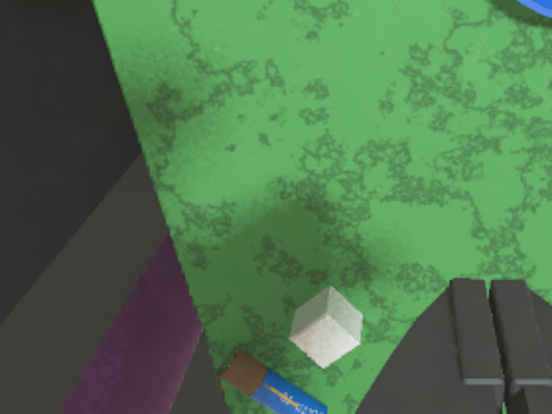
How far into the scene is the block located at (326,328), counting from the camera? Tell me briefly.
It's roughly 36.3 cm from the lens.
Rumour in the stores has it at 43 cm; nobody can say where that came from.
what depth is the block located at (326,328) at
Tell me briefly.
Its depth is about 36.3 cm.
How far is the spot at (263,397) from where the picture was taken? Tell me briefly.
I'd say 40.3 cm.
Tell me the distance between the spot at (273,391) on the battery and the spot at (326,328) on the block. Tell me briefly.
About 6.2 cm, straight-line.
